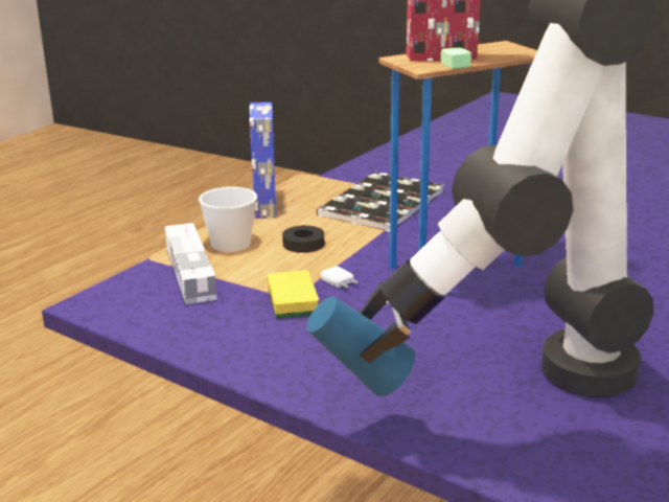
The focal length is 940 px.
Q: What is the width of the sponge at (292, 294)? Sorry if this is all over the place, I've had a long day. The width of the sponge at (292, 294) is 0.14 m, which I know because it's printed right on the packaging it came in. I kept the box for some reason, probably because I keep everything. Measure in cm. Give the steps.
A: Real size = 14.0 cm (given)
No estimate is needed, so the answer is 14.0 cm.
